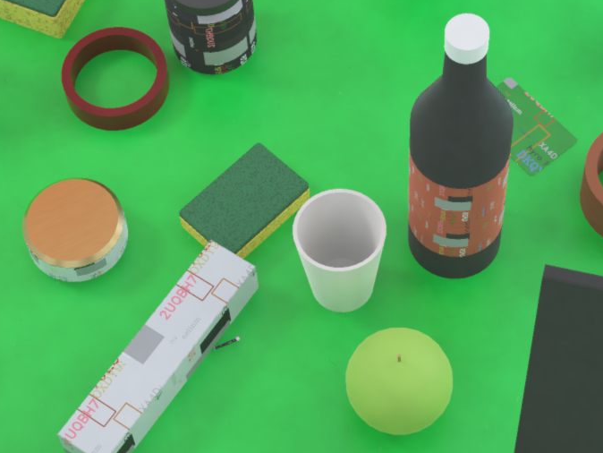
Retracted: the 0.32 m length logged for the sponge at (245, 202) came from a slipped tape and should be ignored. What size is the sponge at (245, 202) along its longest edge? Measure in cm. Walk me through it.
Depth ≈ 150.2 cm
Edge pixels: (201, 243), (287, 166)
Size in the image = √((287 - 201)² + (243 - 166)²) = 115 px
Focal length ≈ 1810 px
Actual size = depth · size in the image / focal length = 150.2 · 115 / 1810 = 9.5 cm
